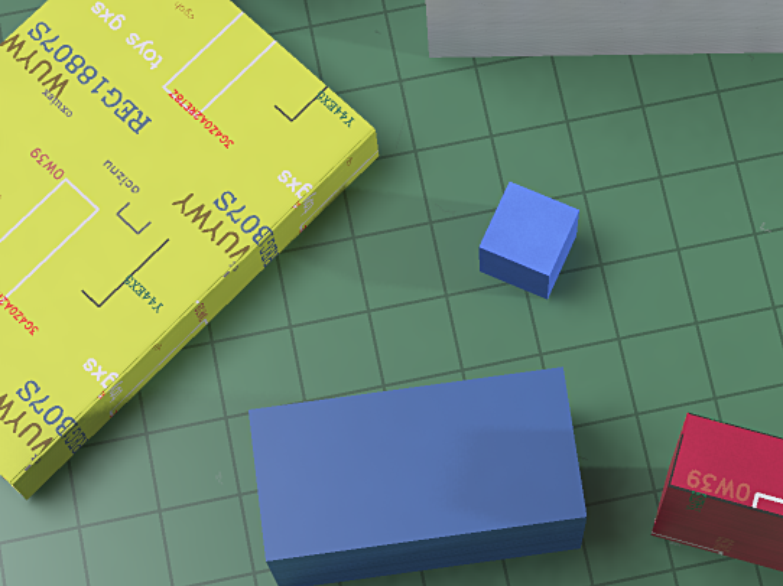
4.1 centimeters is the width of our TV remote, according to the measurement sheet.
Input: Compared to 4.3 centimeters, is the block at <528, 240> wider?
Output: nope
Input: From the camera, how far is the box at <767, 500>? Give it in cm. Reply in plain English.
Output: The z-distance from the camera to the box at <767, 500> is 77.5 centimeters.
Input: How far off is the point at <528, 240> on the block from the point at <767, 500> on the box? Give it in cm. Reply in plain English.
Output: The straight-line distance between the point at <767, 500> on the box and the point at <528, 240> on the block is 15.2 centimeters.
